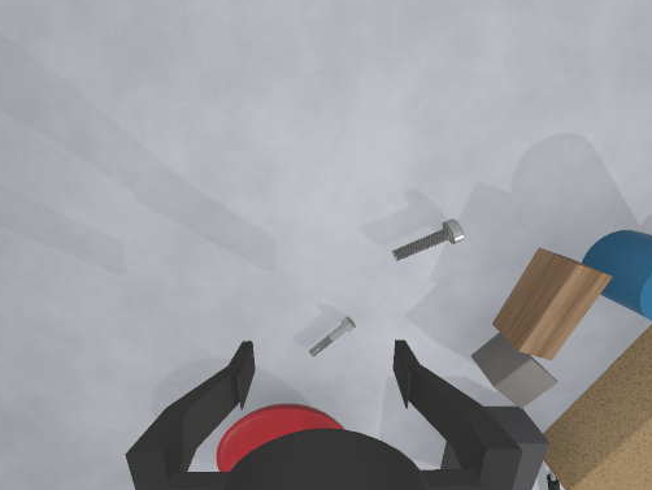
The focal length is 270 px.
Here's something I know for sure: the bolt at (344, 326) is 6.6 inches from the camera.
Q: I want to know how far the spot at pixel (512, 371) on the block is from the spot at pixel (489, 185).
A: 4.2 inches
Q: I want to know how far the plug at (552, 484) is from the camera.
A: 8.7 inches
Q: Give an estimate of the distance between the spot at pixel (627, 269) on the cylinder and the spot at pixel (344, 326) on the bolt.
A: 6 inches
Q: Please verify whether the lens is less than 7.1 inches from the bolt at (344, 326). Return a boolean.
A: True
